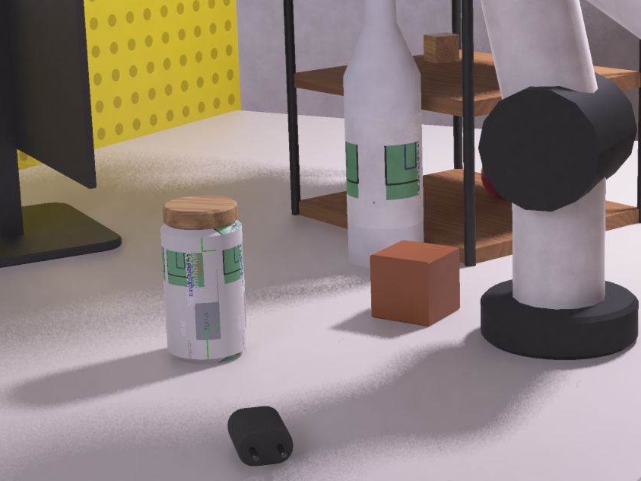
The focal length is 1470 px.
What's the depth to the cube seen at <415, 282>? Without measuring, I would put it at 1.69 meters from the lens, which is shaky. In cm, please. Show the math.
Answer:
Real span ≈ 8.0 cm
Edge pixels: (370, 283), (459, 283)
Span in pixels = 459 − 370 = 89 px
Depth = focal length × real span / span in pixels = 1470 × 8.0 / 89 = 132.1 cm
